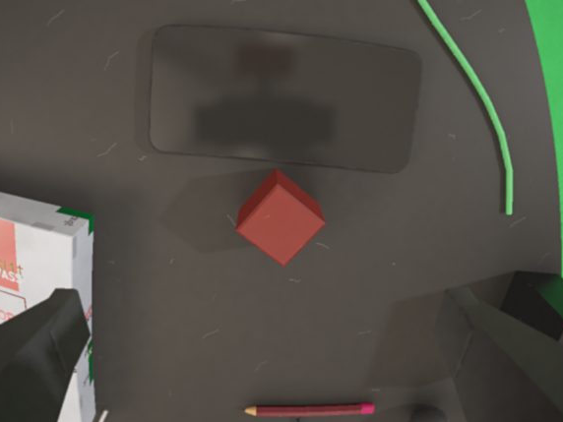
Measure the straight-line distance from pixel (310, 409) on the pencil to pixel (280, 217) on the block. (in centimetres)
19
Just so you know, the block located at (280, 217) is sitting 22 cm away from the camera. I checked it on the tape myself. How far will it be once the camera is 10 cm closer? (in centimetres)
12
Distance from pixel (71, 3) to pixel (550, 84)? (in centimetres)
123
